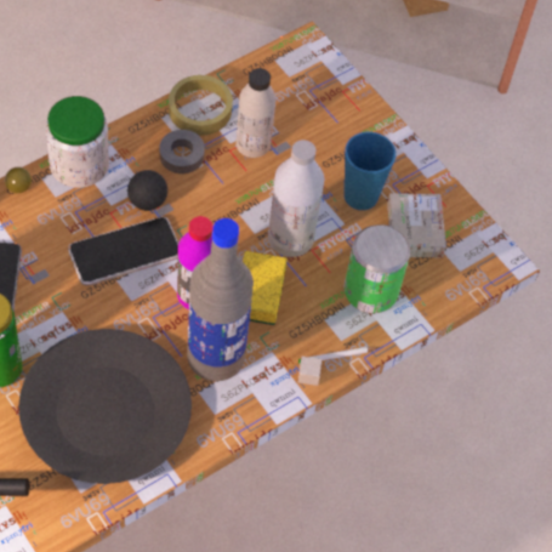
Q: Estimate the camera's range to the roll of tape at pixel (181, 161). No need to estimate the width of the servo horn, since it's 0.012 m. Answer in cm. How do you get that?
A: Actual size ≈ 6.4 cm
Endpoints: (159, 151), (204, 151)
Size in pixels = 204 - 159 = 45 px
Focal length ≈ 1450 px
Depth = focal length · actual size / size in pixels = 1450 · 6.4 / 45 = 206.2 cm
